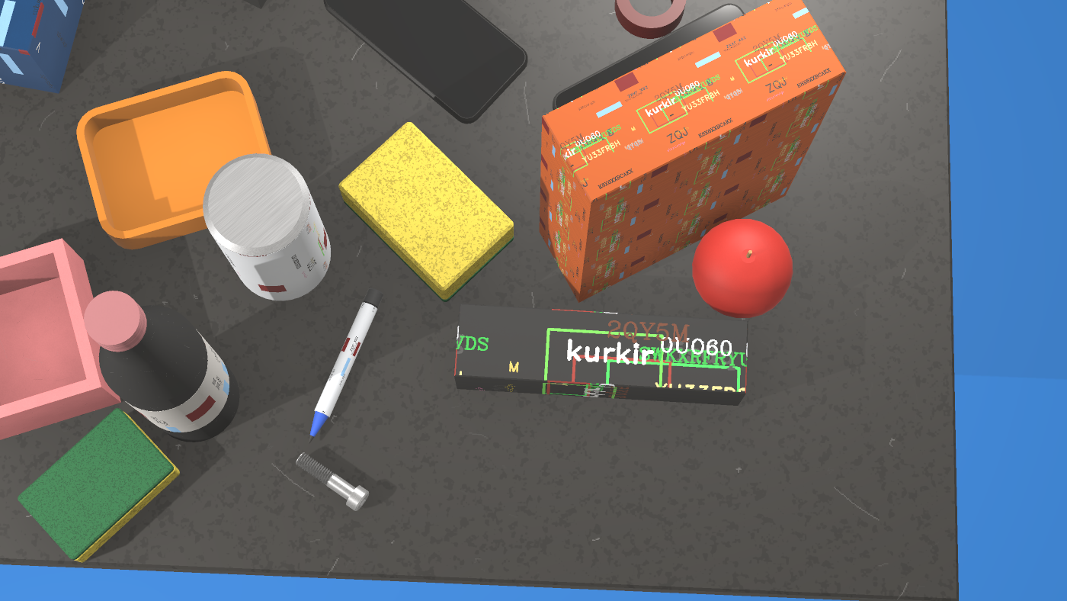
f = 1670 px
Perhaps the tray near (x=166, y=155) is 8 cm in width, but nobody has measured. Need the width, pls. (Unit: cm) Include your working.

Depth ≈ 113.3 cm
Opposite edges: (89, 186), (265, 134)
Apparent span = √((265 - 89)² + (186 - 134)²) = 184 px
Real span = depth · apparent span / focal length = 113.3 · 184 / 1670 = 12.5 cm
